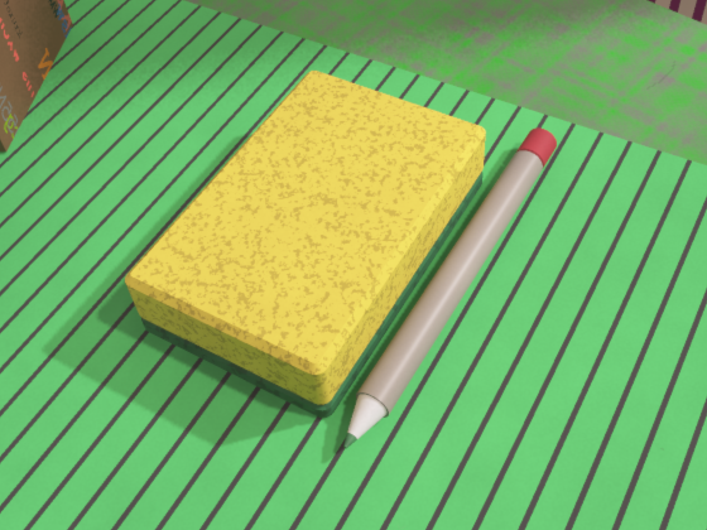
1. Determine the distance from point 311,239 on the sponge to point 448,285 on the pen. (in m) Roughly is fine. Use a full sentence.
Measured point to point, point 311,239 on the sponge and point 448,285 on the pen are 0.04 m apart.
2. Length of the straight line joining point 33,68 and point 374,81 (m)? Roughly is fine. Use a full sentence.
In the real scene, point 33,68 and point 374,81 are separated by 0.12 m, point to point.
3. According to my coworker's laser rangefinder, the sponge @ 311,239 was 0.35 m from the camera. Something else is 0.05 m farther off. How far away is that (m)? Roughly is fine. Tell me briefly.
It works out to 0.4 m.
